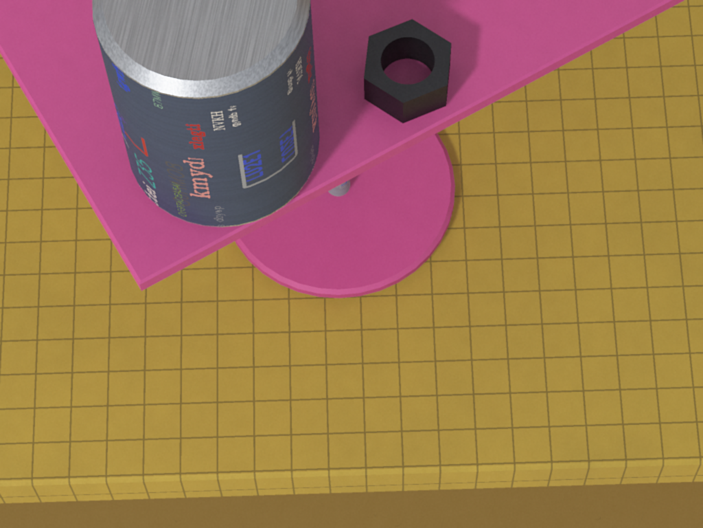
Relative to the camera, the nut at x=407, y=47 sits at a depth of 0.797 metres.
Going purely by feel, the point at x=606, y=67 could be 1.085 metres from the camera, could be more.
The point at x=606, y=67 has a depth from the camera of 1.033 metres.
